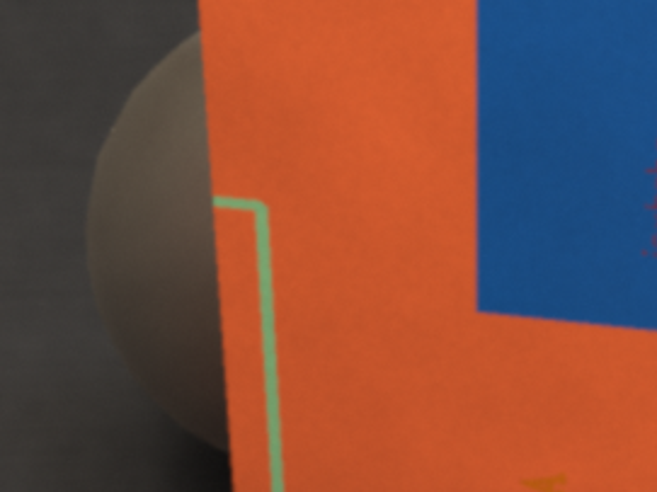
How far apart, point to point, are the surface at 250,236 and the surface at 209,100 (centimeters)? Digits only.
1.8
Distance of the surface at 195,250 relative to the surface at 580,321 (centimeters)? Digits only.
8.7
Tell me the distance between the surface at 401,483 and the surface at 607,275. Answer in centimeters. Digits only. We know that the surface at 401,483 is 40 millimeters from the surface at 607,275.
4
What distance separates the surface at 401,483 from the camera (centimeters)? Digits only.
32.7
